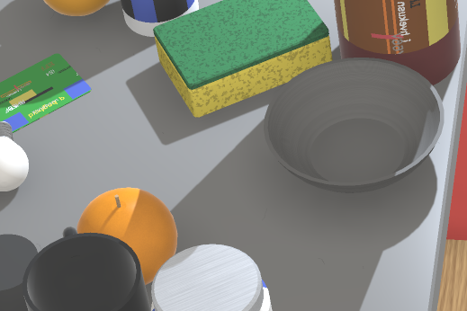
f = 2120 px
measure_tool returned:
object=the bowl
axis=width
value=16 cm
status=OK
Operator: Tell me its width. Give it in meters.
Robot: 0.16
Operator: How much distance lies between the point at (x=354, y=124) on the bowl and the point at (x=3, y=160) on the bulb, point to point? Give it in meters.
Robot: 0.33
